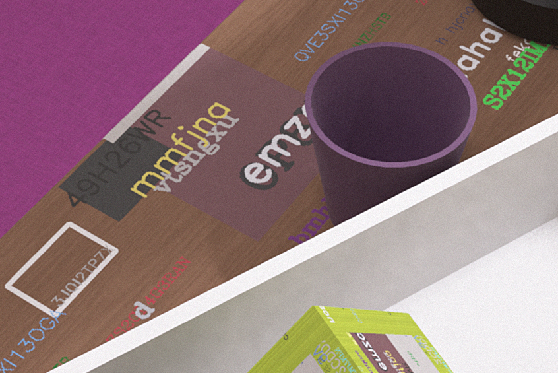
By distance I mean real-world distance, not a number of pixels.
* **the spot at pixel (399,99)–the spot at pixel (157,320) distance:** 19.2 centimetres
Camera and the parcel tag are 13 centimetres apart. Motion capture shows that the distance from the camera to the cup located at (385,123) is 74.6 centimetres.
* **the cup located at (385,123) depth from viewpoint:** 74.6 centimetres
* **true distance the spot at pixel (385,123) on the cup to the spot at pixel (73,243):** 16.9 centimetres
